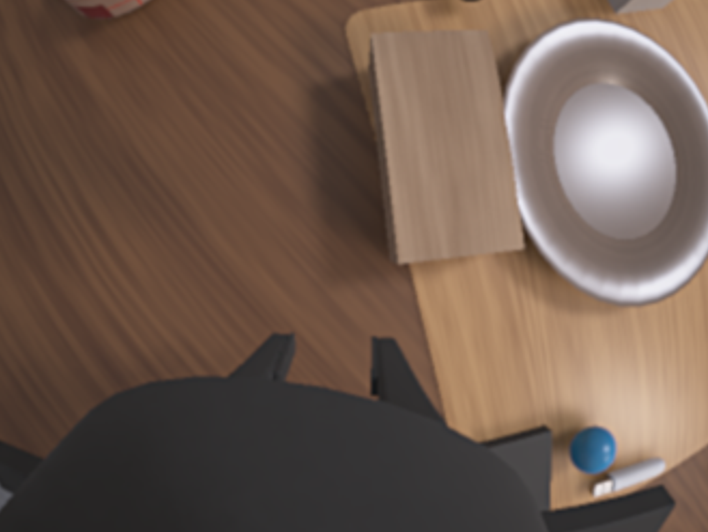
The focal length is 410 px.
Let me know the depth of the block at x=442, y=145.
around 14.5 cm
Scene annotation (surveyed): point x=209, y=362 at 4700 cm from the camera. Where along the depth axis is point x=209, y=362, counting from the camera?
4700 cm can't be right. It looks like about 18.4 cm.
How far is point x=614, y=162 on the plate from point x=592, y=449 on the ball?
around 14.3 cm
